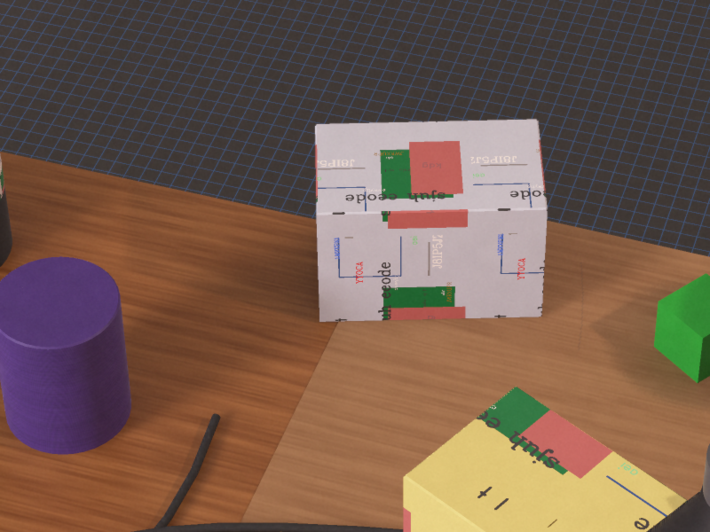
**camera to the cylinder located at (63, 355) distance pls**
about 120.9 cm

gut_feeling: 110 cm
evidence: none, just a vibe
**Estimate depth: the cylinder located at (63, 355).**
about 120.9 cm

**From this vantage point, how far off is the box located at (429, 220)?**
about 126.9 cm

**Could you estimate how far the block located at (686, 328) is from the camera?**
about 127 cm

